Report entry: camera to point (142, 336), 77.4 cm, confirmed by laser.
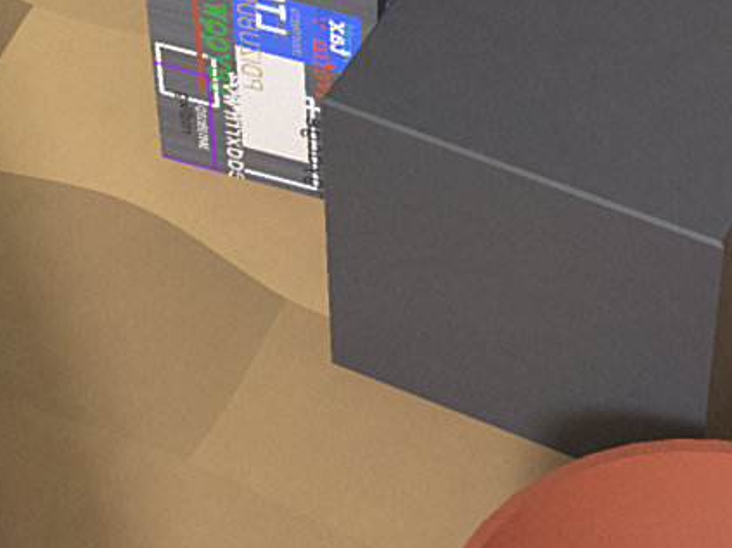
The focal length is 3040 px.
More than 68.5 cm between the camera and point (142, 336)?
Yes.

